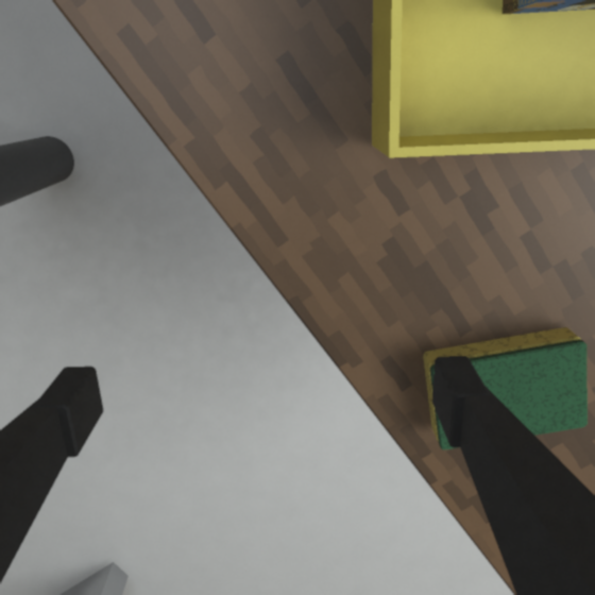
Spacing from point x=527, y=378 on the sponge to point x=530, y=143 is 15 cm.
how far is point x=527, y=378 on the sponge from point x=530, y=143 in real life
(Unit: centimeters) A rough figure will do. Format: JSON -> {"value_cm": 15}
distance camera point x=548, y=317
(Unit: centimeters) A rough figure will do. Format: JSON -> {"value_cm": 36}
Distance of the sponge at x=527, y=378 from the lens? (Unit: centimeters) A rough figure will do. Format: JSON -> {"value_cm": 34}
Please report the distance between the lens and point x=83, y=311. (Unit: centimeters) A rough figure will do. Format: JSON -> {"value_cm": 126}
